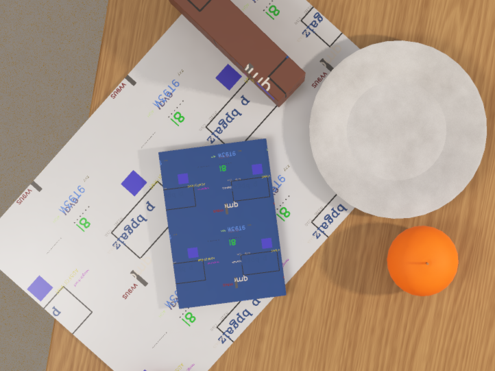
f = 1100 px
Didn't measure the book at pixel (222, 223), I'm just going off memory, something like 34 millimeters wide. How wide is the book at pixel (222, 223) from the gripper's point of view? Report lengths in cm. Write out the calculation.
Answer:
Distance from the camera ≈ 123.6 cm
Endpoints: (169, 230), (275, 216)
Apparent size = √((275 - 169)² + (230 - 216)²) = 107 px
True size = distance from the camera × apparent size / focal length = 123.6 × 107 / 1100 = 12.0 cm
